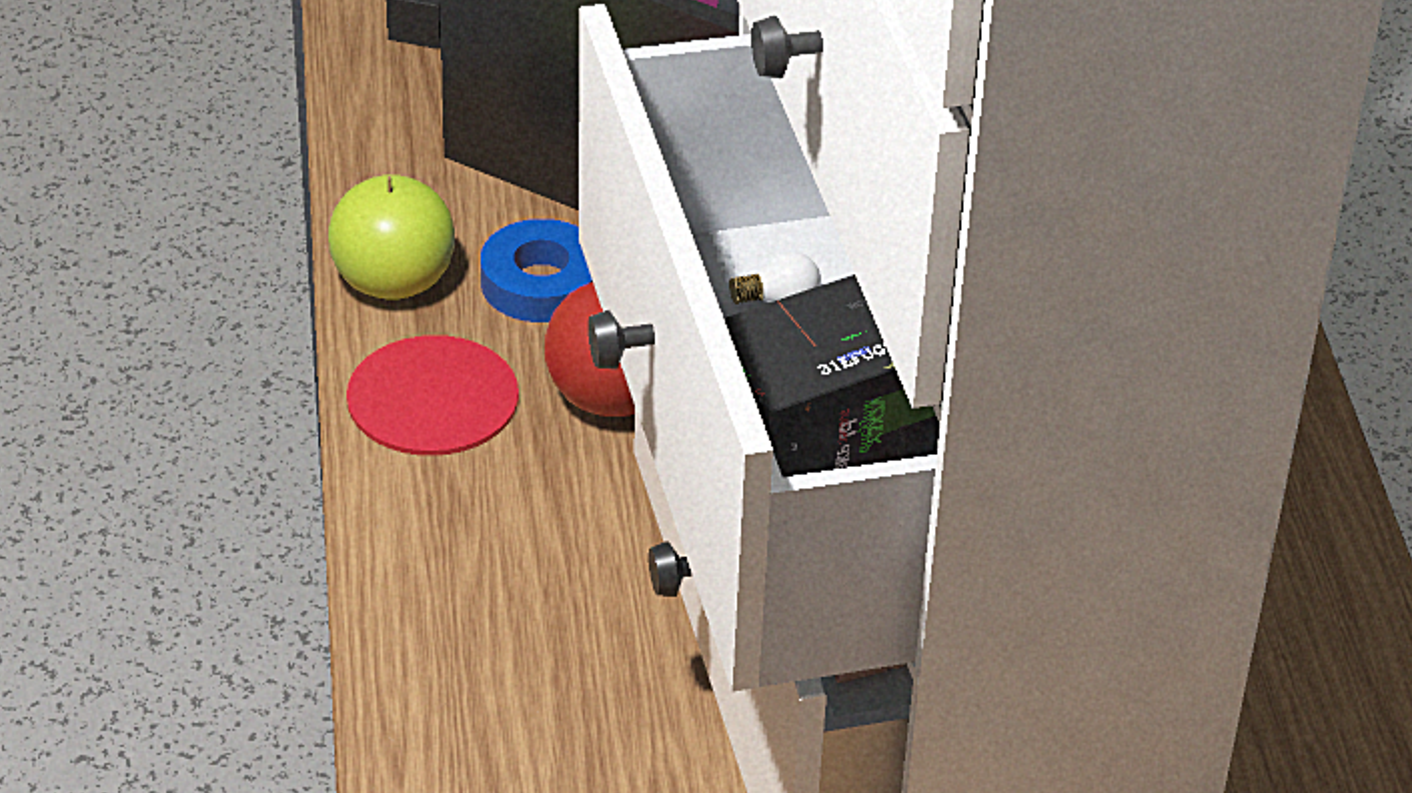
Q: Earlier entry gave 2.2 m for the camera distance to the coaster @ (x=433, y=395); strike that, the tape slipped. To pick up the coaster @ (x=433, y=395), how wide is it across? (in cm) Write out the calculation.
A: Distance from the camera ≈ 184.8 cm
Edge pixels: (347, 395), (517, 395)
Size in the image = 517 − 347 = 170 px
Focal length ≈ 3350 px
Physical size = distance from the camera × size in the image / focal length = 184.8 × 170 / 3350 = 9.4 cm
